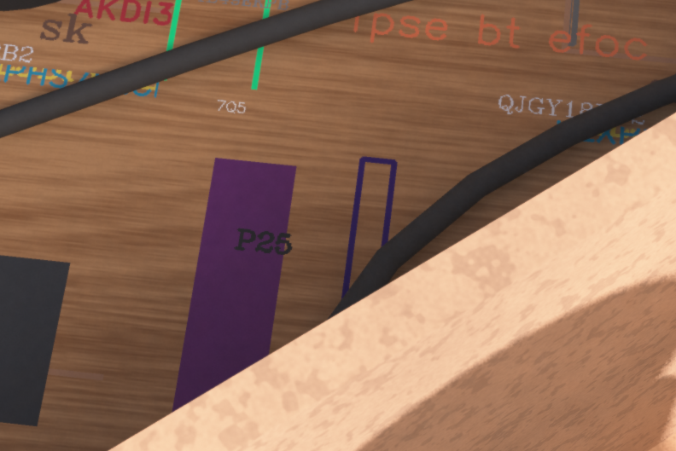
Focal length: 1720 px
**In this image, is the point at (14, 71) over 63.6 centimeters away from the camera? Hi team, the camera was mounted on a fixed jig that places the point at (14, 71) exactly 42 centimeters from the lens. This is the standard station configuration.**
no

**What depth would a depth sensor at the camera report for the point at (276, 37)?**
41.8 centimeters

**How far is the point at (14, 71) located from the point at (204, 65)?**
4.7 centimeters

